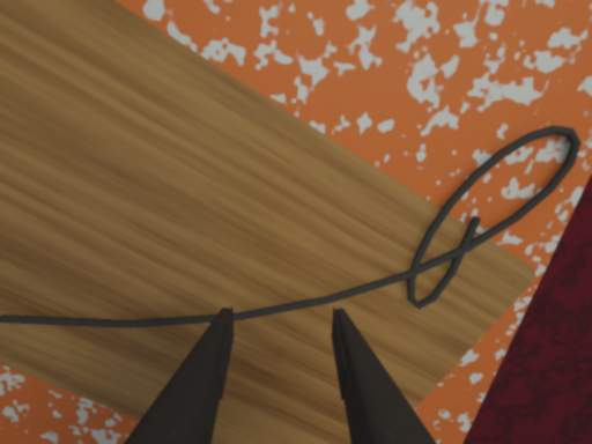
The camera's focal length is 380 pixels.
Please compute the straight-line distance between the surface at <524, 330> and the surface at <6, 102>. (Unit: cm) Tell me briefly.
The surface at <524, 330> and the surface at <6, 102> are 129.4 cm apart.
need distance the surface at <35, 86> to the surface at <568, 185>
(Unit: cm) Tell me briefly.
The distance from the surface at <35, 86> to the surface at <568, 185> is 25.7 cm.
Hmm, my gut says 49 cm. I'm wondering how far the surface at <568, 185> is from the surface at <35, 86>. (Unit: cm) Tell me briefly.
Taking depth into account, the surface at <35, 86> and the surface at <568, 185> are 25.7 cm apart.
